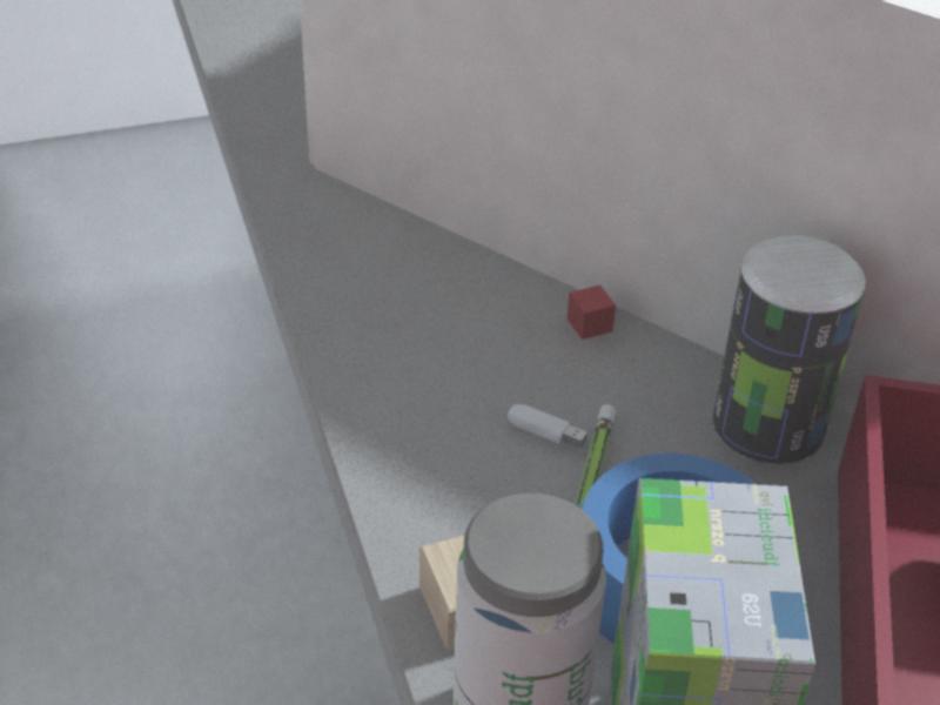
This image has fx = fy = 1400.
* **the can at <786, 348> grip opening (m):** 0.06
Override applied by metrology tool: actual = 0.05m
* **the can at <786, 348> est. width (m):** 0.05
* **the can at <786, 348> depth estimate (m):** 0.59
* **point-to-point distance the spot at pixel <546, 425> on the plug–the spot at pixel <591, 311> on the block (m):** 0.08
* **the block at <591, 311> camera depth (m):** 0.69
